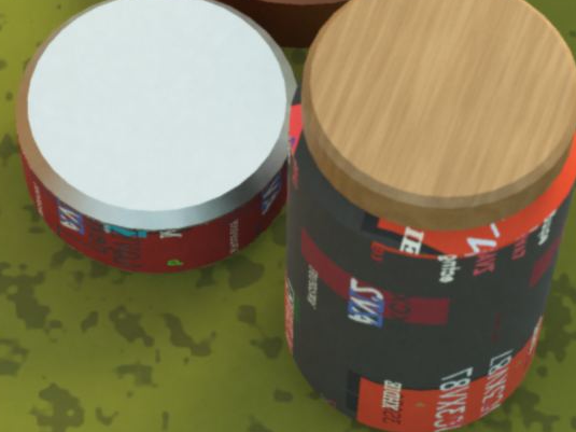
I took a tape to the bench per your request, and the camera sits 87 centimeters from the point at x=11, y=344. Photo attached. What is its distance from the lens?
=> 87 centimeters
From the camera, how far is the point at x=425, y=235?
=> about 72.1 centimeters
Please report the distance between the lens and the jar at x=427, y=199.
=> about 70.4 centimeters
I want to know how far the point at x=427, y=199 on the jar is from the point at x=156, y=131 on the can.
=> about 19 centimeters
